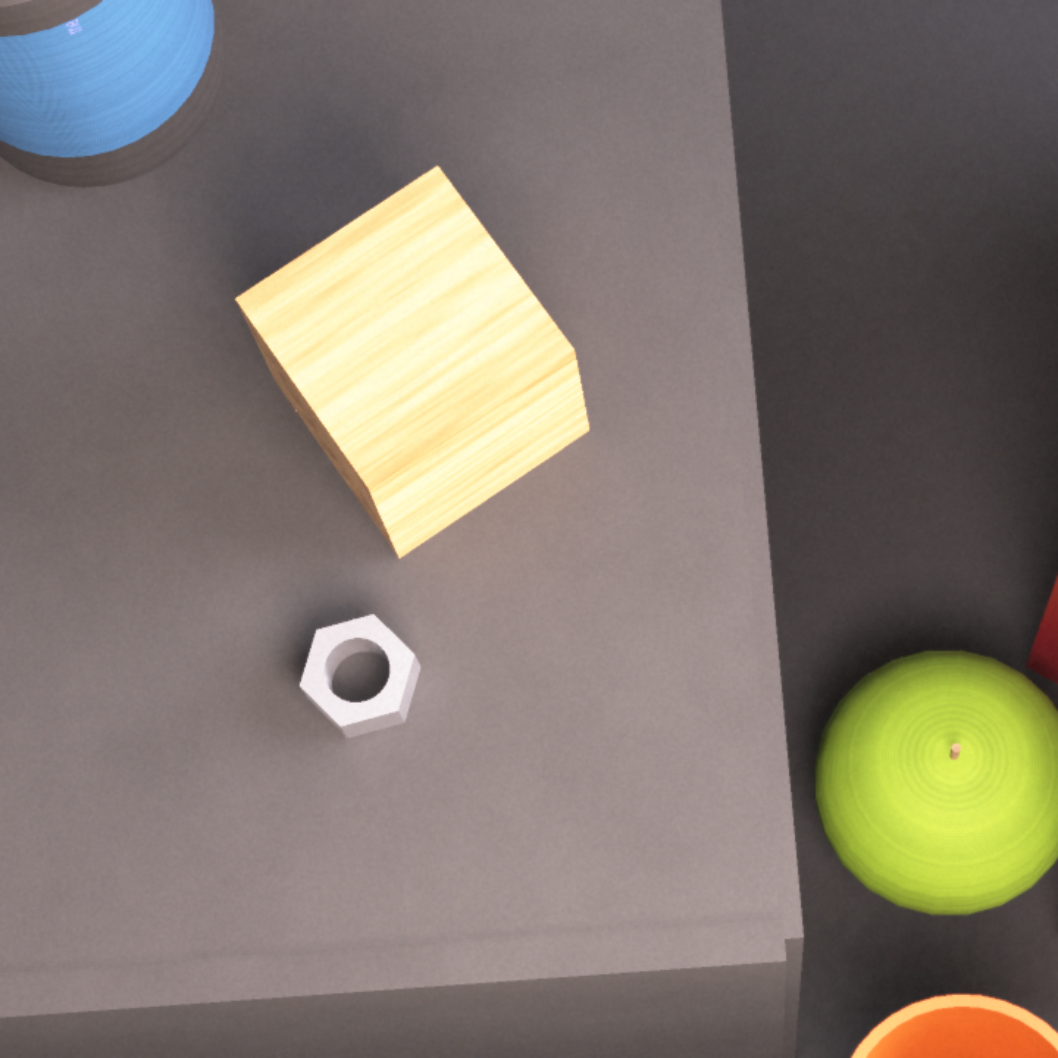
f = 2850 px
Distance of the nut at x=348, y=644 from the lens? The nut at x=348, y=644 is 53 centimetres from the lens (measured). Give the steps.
Distance ≈ 53.0 cm (as stated)
No estimate is needed, so the answer is 53.0 cm.
